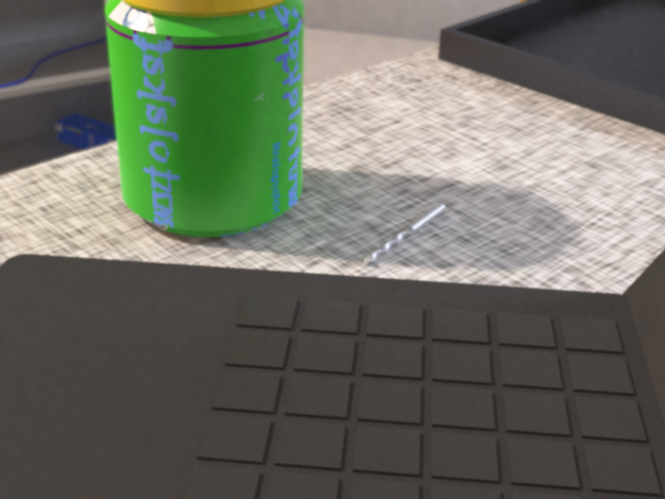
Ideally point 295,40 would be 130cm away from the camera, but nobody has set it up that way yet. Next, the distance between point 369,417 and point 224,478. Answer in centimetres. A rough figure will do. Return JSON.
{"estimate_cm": 4}

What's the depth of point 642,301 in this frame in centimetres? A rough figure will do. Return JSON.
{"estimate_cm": 31}

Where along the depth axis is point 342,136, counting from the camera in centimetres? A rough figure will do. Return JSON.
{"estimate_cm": 45}

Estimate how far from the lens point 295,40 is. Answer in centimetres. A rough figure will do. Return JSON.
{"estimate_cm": 34}

